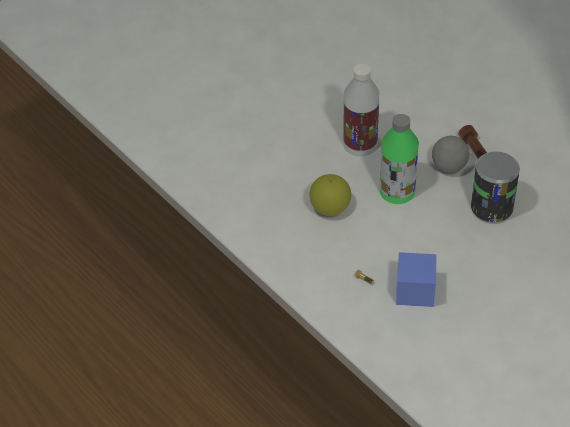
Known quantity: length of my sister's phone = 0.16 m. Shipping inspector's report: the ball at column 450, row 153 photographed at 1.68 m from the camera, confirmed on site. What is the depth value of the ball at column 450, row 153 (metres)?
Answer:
1.68 m
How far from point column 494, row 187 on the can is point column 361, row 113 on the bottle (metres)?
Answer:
about 0.2 m
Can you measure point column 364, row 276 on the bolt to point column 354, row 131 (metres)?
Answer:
about 0.22 m
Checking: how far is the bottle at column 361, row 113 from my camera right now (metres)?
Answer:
about 1.68 m
